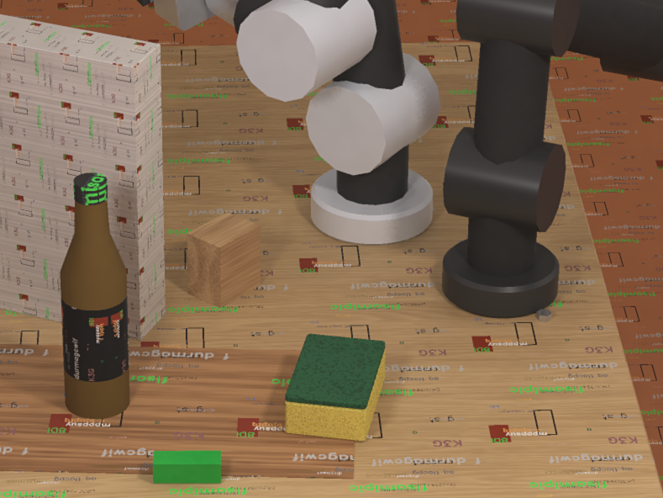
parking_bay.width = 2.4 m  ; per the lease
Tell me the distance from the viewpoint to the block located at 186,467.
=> I'd estimate 2.52 m.
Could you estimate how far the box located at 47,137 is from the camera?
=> Roughly 2.67 m from the viewpoint.
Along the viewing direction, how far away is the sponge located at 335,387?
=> I'd say 2.59 m.
